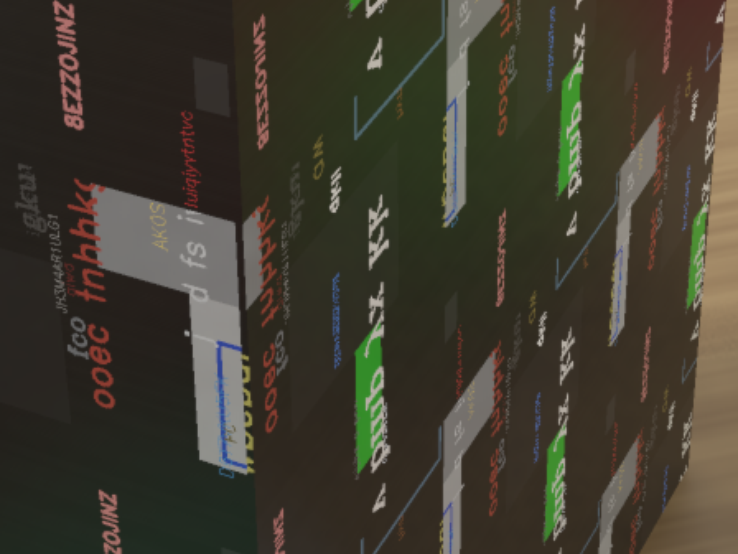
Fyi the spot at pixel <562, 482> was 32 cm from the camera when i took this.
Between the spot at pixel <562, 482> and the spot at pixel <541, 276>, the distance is 4 cm.
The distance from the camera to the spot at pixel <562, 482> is 32 cm.
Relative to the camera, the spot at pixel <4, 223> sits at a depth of 22.1 cm.
